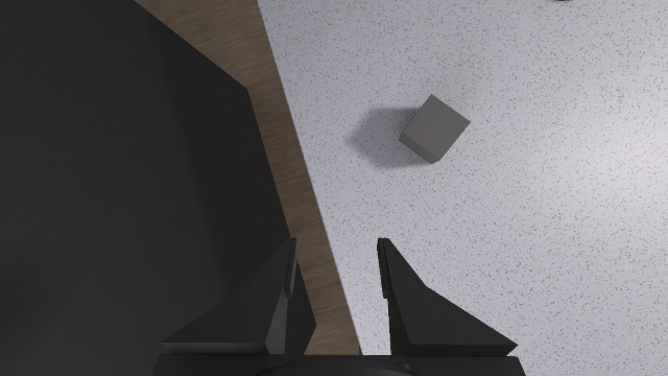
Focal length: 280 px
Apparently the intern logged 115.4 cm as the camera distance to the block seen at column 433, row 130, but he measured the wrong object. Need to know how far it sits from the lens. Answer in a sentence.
I'd estimate 33 cm.
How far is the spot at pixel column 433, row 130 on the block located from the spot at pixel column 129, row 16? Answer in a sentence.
It comes to 75.1 cm.
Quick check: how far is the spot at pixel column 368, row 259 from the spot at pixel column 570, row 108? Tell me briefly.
roughly 32.6 cm
